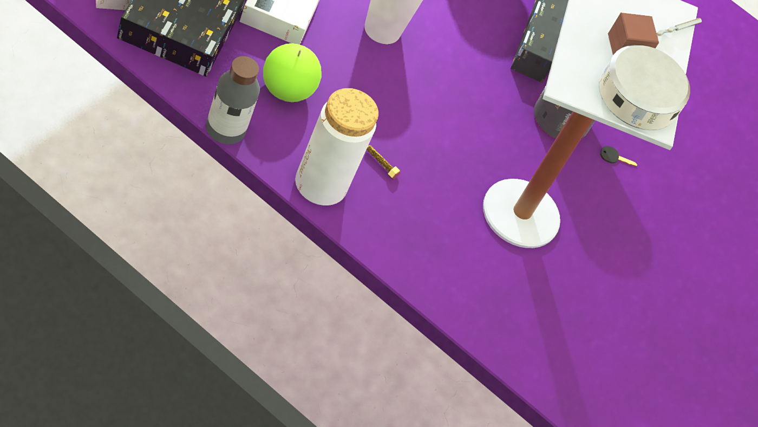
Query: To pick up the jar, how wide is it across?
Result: 0.06 m
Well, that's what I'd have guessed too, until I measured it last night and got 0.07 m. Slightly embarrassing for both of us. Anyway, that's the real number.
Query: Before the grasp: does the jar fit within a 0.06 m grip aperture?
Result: no
